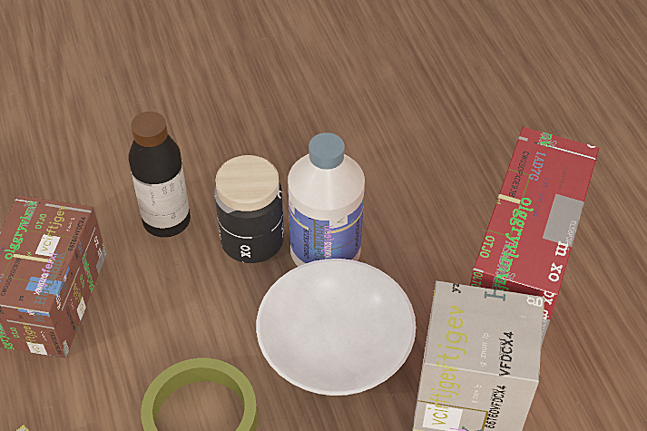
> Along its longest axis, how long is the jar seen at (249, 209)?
close to 10.2 centimetres
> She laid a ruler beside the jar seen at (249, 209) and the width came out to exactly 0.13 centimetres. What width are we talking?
That 0.13 centimetres doesn't fit this picture. I'd estimate 5.8 centimetres.
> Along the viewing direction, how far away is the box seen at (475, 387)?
Its depth is about 72 centimetres.
